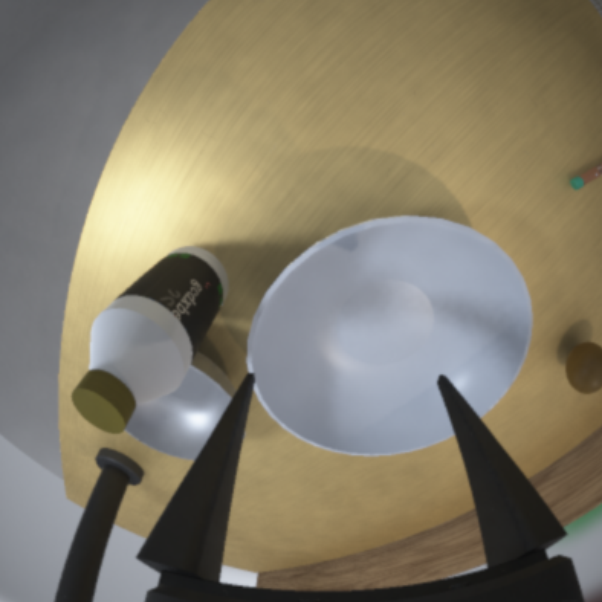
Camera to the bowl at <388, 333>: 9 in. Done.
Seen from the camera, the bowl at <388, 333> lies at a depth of 9 in.
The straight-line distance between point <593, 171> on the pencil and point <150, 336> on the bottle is 13 in.
